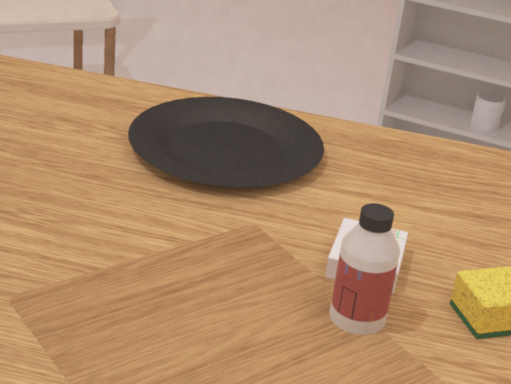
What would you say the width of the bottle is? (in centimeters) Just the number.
5.3
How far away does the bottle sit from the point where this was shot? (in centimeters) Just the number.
84.1
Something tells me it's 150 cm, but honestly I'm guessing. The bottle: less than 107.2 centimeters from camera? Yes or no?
Yes
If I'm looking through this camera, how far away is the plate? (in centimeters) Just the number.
118
